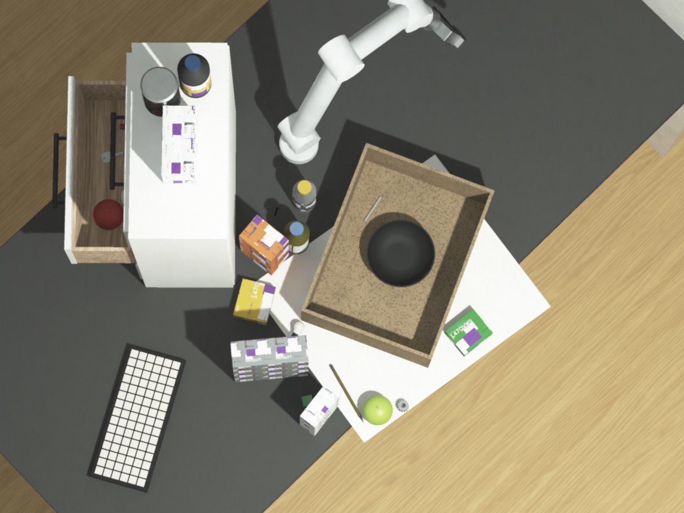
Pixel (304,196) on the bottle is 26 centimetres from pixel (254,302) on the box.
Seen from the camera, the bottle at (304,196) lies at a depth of 466 centimetres.
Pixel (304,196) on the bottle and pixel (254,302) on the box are 26 centimetres apart.
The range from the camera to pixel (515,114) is 483 centimetres.
